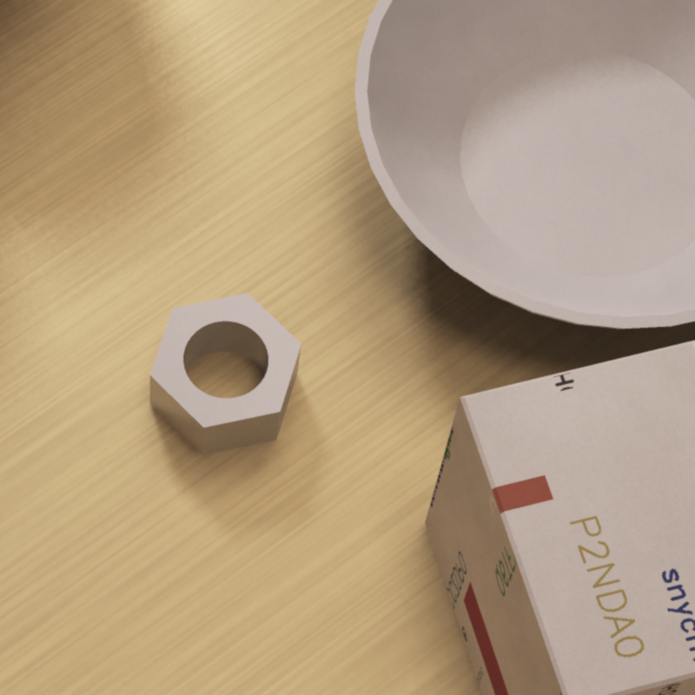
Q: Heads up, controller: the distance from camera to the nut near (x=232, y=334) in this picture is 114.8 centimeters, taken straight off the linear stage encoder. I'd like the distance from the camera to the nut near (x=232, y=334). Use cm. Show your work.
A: Distance from the camera = 114.8 cm (your figure)
Answer: 114.8 cm
